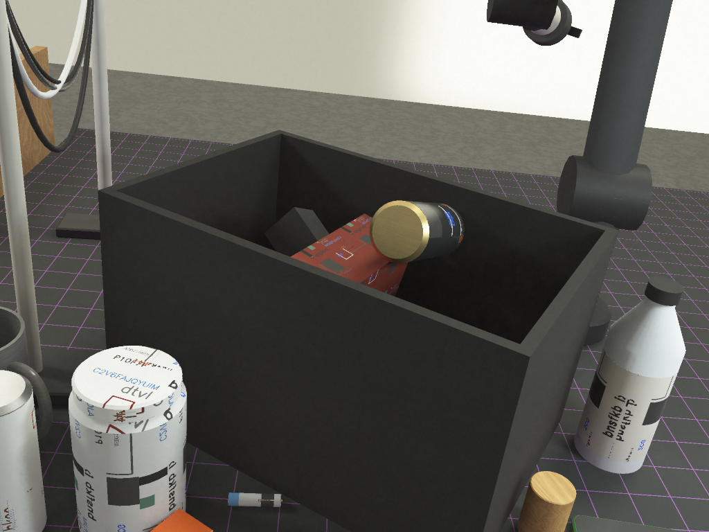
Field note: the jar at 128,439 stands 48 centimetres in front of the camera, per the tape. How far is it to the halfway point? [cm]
24 centimetres
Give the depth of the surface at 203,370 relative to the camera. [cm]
roughly 60.1 centimetres
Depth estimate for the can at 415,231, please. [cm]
roughly 58.3 centimetres
